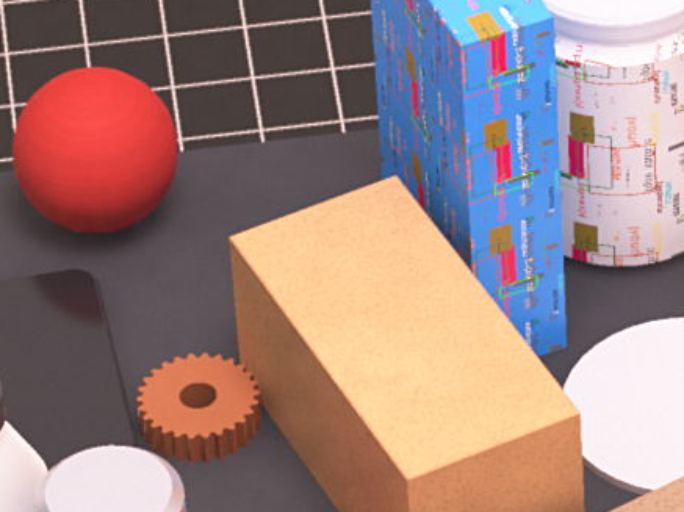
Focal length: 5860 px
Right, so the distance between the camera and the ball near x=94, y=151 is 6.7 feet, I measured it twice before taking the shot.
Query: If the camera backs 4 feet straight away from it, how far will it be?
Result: 10.7 feet
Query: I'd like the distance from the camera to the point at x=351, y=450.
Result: ~6.3 feet
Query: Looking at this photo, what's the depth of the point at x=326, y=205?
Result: ~6.5 feet
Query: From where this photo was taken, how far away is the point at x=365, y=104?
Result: ~10.5 feet
